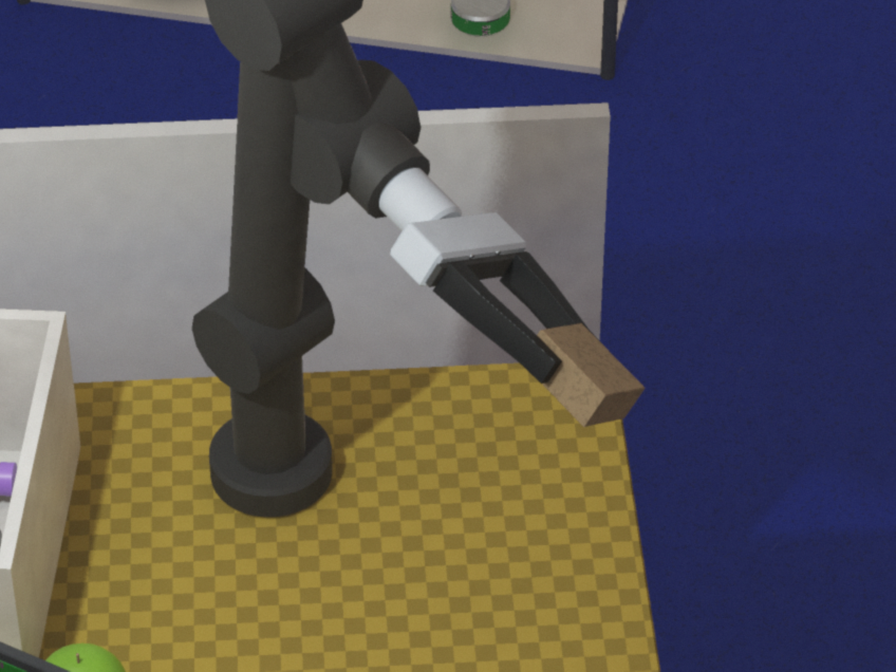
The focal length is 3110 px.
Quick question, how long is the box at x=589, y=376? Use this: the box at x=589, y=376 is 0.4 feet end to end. 0.4 feet
